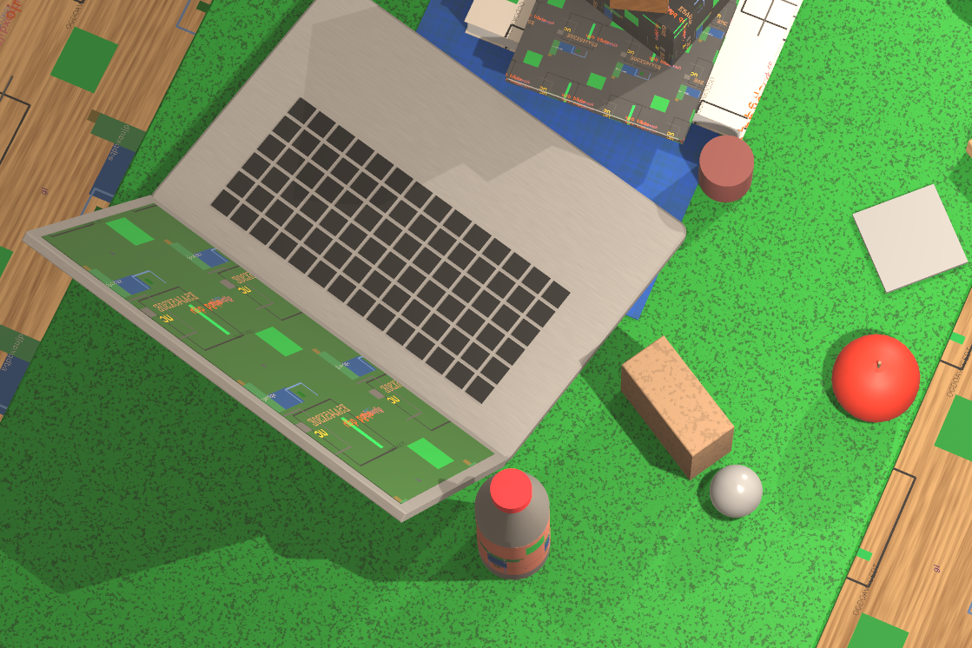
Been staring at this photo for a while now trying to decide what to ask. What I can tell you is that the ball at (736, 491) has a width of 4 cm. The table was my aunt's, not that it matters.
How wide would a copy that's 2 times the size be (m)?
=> 0.08
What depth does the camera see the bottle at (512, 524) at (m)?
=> 3.06
